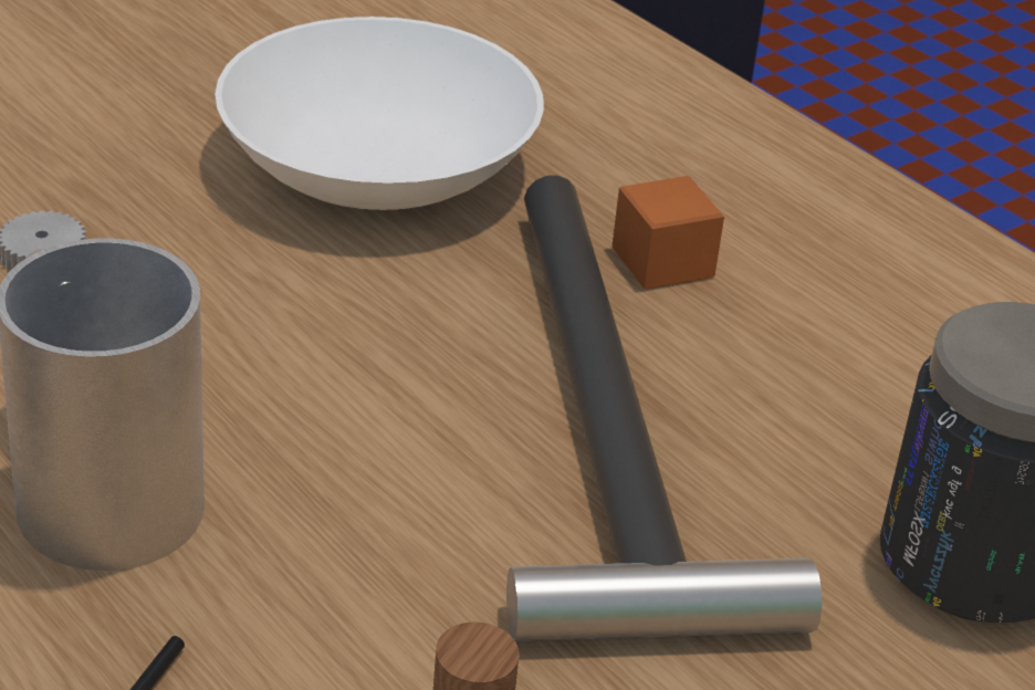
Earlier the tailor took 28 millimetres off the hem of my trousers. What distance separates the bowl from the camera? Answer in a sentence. The distance from the camera to the bowl is 1039 millimetres.
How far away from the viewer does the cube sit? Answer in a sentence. The range from the camera to the cube is 909 millimetres.
